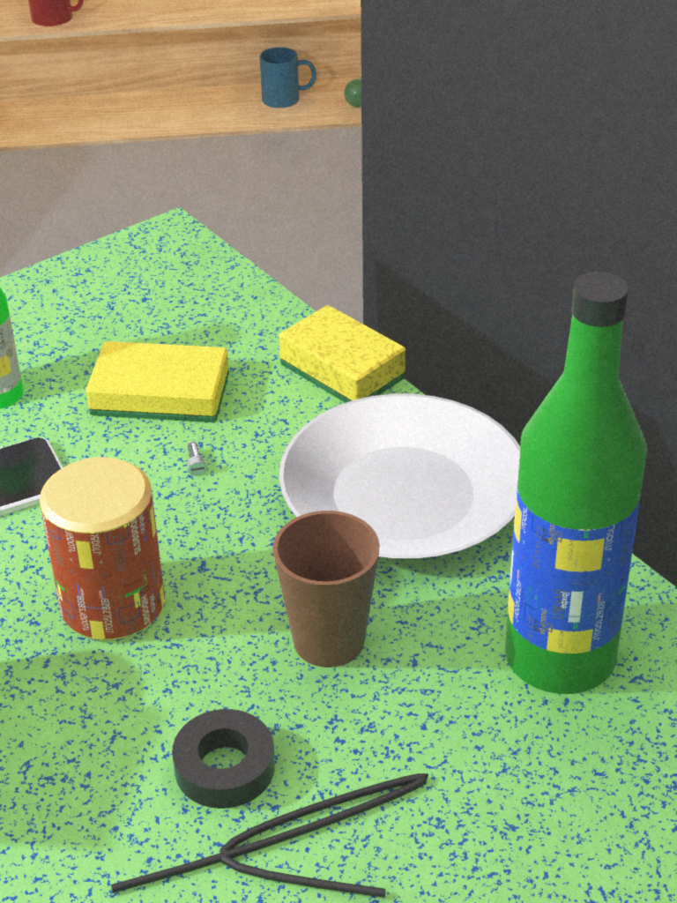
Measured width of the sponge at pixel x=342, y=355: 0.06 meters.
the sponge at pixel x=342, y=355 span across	0.06 meters
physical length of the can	0.11 meters
